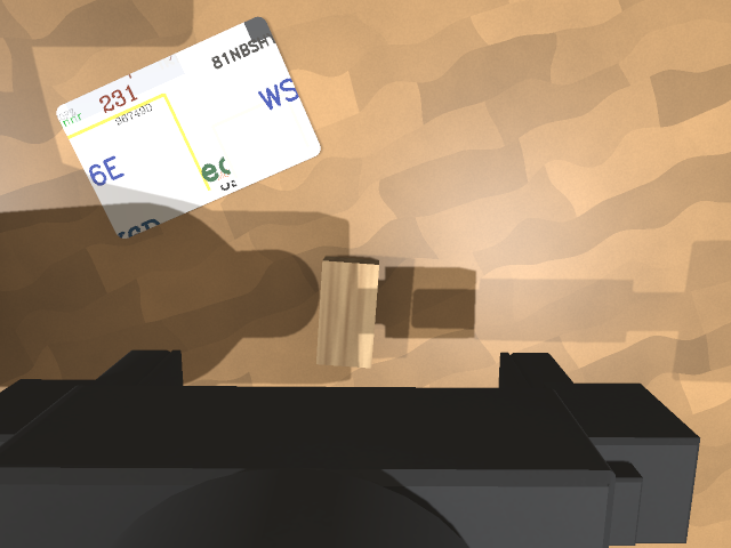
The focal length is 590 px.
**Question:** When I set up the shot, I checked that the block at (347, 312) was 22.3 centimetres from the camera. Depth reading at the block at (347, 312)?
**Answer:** 22.3 centimetres

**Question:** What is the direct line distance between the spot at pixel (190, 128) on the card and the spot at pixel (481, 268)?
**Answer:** ~12.3 centimetres

